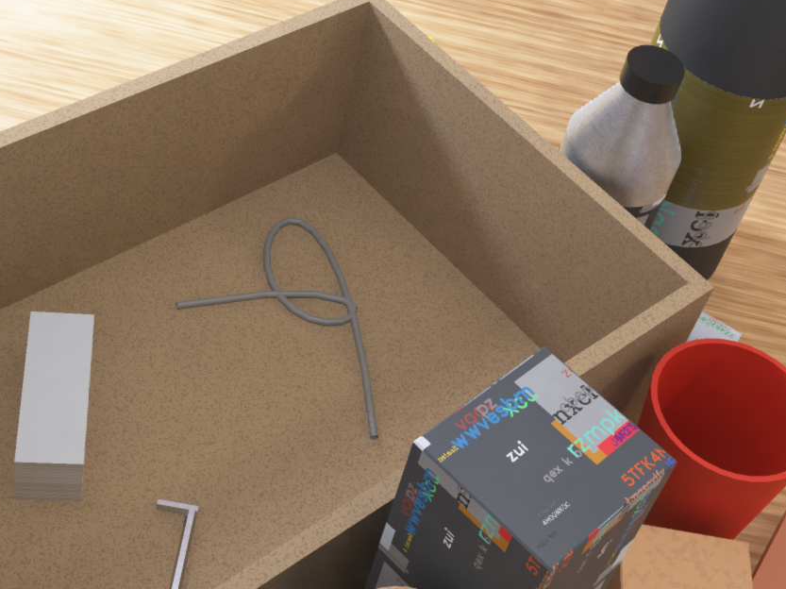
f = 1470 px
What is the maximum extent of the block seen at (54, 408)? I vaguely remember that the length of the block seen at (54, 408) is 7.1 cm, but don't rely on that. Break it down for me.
Depth ≈ 71.3 cm
Endpoints: (46, 500), (59, 313)
Apparent size = √((59 - 46)² + (500 - 313)²) = 187 px
True size = depth · apparent size / focal length = 71.3 · 187 / 1470 = 9.1 cm
